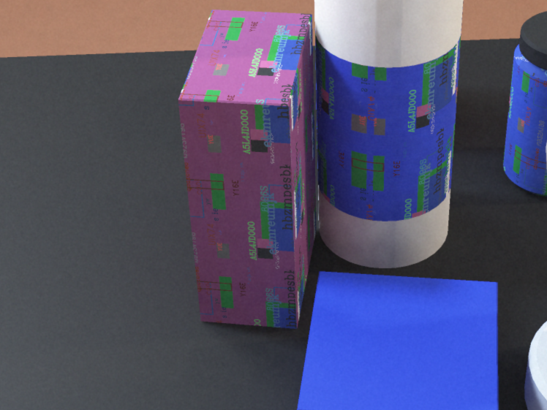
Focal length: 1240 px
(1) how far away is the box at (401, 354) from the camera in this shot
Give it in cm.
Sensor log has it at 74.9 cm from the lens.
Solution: 74.9 centimeters
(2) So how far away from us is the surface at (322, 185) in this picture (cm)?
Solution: 89.4 centimeters
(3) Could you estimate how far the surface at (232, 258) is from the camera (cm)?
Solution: 82.1 centimeters
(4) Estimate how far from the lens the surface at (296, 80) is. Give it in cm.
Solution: 76.4 centimeters
